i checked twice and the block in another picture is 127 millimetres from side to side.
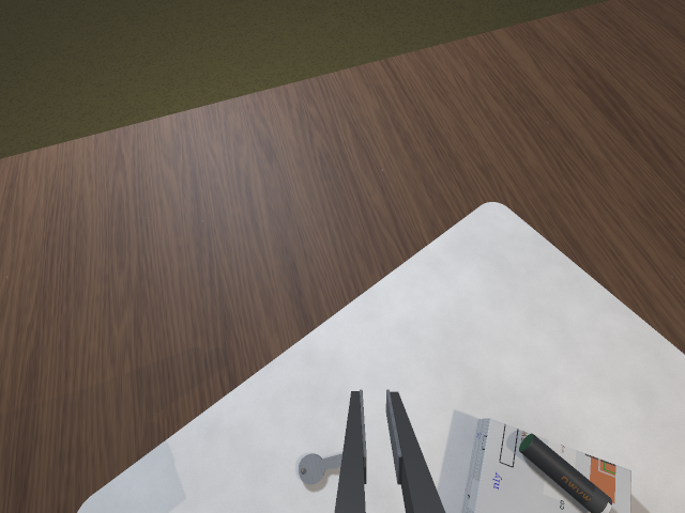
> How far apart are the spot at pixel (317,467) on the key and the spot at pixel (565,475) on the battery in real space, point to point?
Just about 159 millimetres.
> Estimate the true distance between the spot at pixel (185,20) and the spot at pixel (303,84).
I'd say 1759 millimetres.
